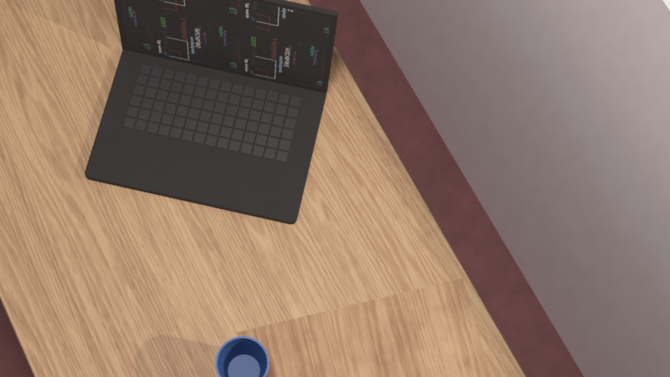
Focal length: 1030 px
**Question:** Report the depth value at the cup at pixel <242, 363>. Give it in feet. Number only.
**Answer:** 5

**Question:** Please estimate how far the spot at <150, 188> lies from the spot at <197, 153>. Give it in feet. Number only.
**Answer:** 0.3

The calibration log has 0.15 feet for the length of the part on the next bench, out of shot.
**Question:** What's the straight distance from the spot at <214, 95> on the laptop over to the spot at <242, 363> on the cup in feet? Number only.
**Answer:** 1.4

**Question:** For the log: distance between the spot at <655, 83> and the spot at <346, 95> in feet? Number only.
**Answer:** 1.6

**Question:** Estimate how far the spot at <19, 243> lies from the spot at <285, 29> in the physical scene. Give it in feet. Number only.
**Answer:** 1.7

